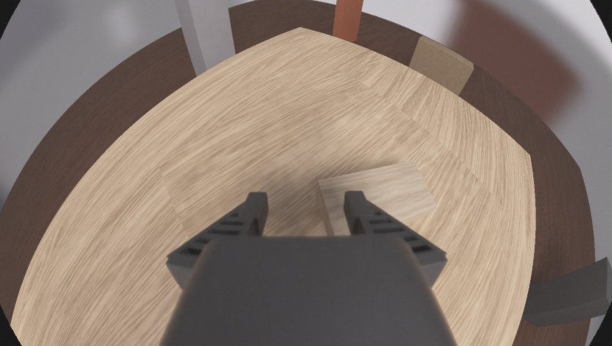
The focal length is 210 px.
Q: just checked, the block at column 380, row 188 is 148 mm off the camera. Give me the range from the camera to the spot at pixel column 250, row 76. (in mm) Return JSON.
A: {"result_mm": 261}
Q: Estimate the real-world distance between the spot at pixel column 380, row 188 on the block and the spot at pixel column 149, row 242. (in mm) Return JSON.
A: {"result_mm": 200}
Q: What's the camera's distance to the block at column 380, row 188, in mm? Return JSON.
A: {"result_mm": 148}
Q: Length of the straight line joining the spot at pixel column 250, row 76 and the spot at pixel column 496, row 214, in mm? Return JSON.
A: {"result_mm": 362}
